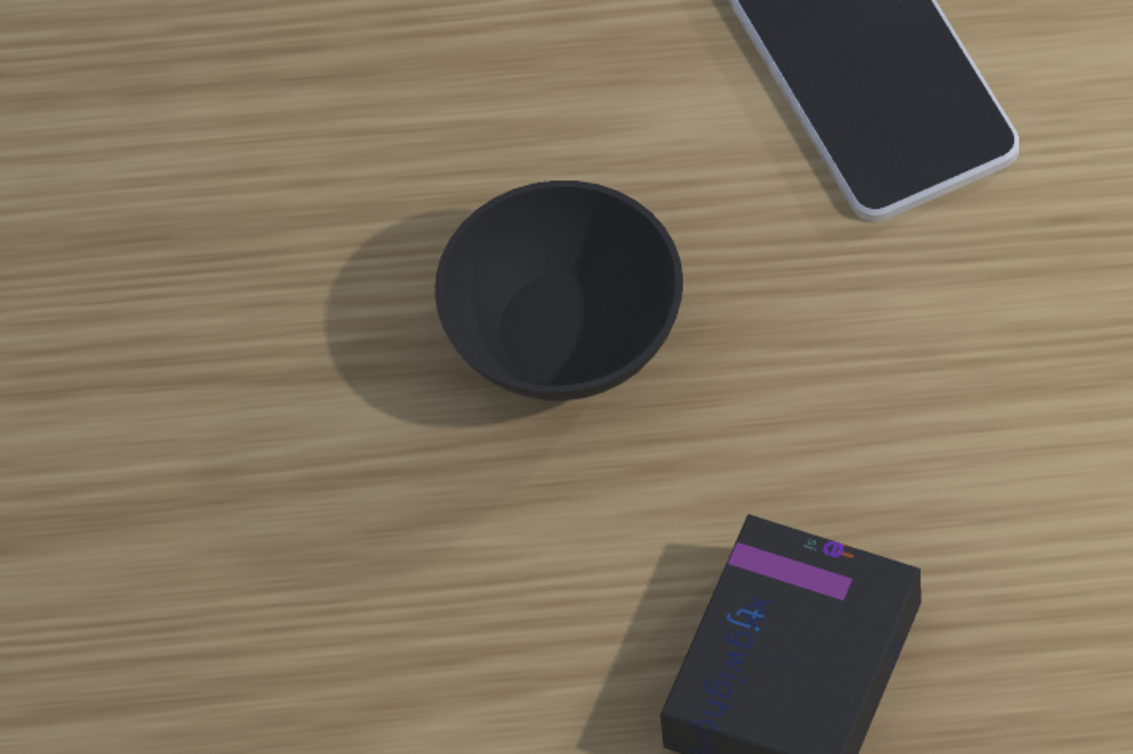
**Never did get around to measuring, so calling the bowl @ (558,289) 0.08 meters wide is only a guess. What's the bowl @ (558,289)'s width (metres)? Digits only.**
0.09

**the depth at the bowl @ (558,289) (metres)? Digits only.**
2.61

